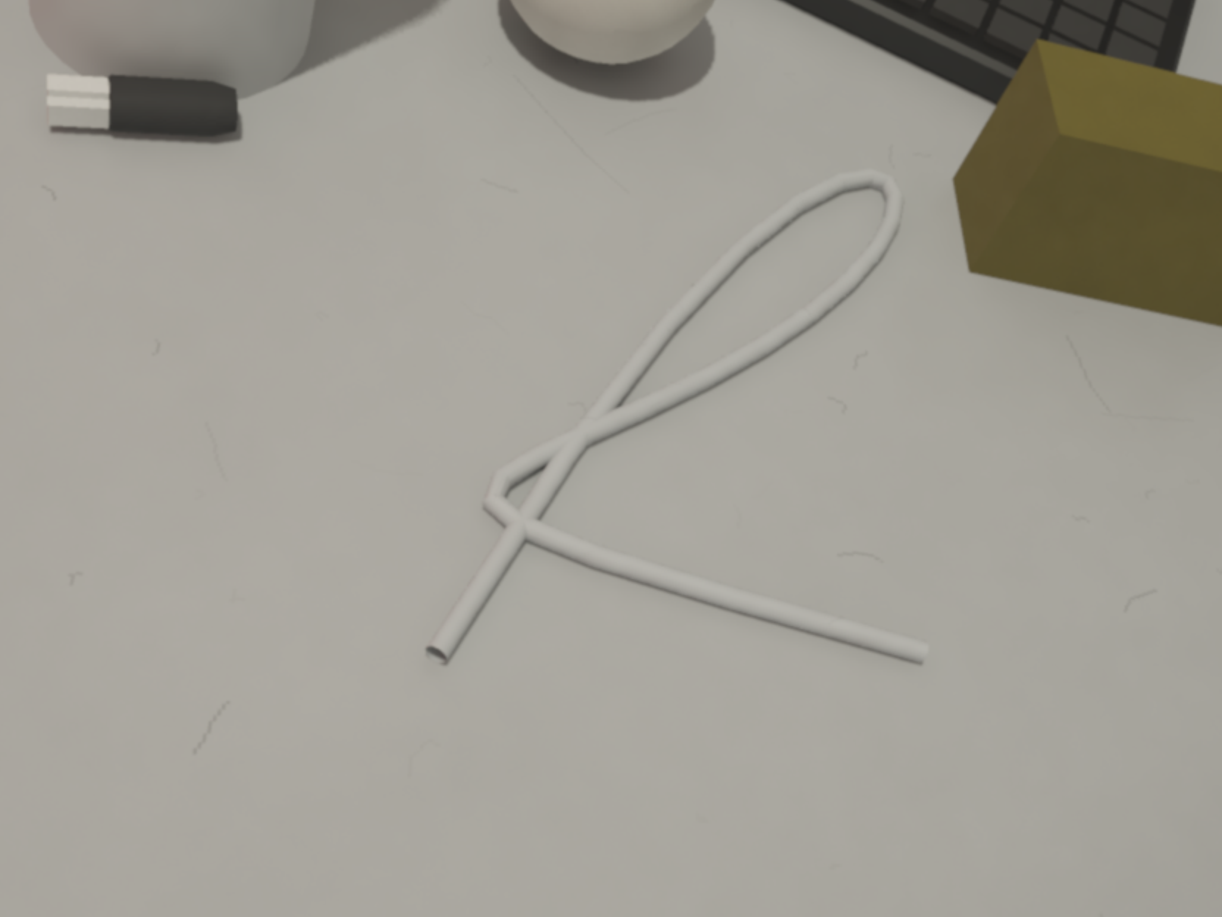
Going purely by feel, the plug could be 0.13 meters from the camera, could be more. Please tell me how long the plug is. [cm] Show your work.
Depth: about 40.5 cm
Endpoints: (47, 100), (237, 109)
Apparent span = sqrt((237 - 47)^2 + (109 - 100)^2) = 190 px
Focal length: about 1600 px
Actual span = depth * apparent span / focal length = 40.5 * 190 / 1600 = 4.8 cm
